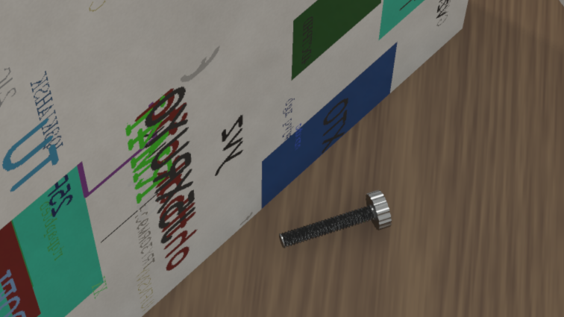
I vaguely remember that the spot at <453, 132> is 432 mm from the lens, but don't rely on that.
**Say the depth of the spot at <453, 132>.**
Its depth is about 510 mm.

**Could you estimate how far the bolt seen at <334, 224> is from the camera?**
486 mm.

